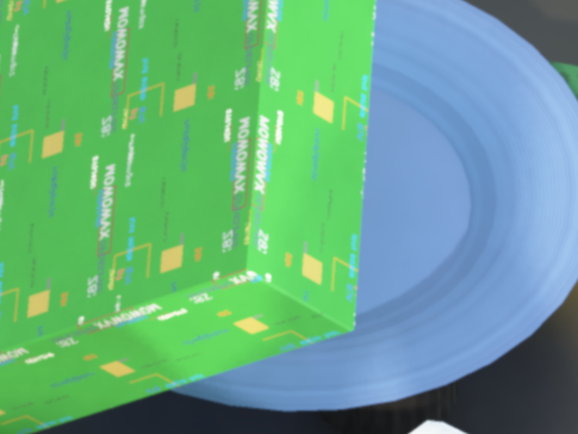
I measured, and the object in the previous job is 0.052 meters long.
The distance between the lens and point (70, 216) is 2.1 meters.
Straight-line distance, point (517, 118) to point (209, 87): 0.2 meters.
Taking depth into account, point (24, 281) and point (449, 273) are 0.2 meters apart.
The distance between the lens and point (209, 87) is 2.1 meters.
